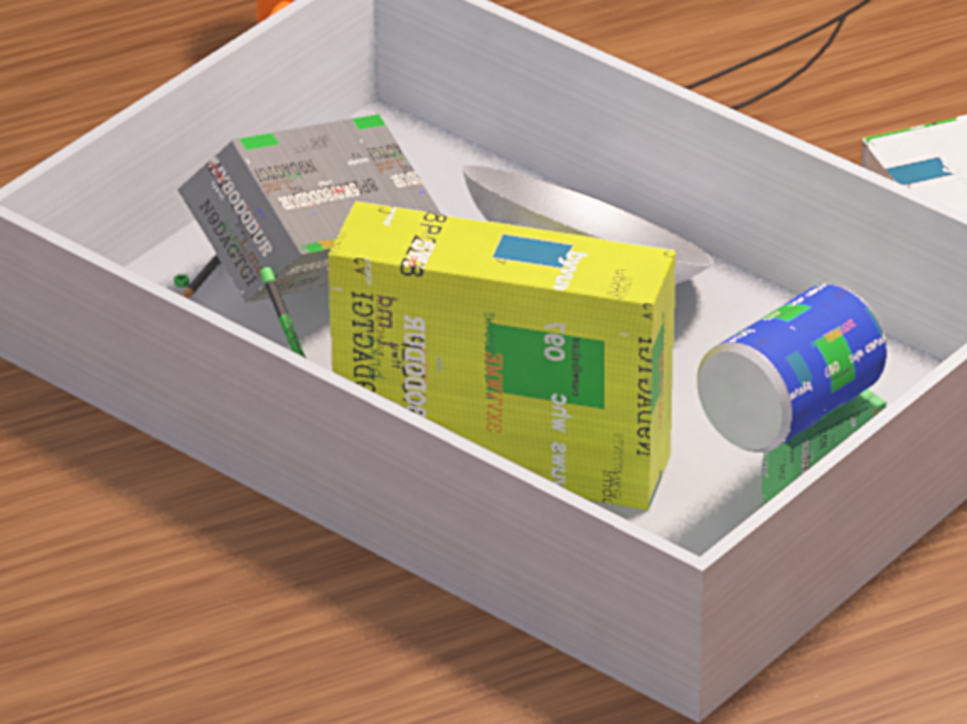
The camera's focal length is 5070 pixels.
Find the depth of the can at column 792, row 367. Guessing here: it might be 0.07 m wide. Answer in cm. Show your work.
Real size ≈ 7.1 cm
Endpoints: (762, 319), (822, 416)
Size in the image = √((822 − 762)² + (416 − 319)²) = 114 px
Depth = focal length × real size ÷ size in the image = 5070 × 7.1 ÷ 114 = 315.8 cm
